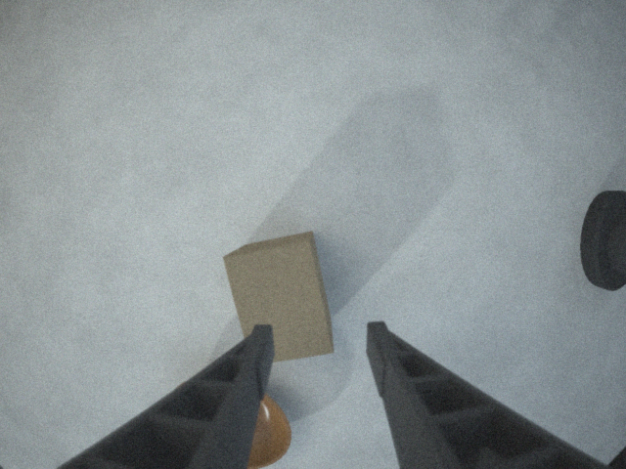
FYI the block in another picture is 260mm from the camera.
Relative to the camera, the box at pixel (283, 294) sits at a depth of 150mm.
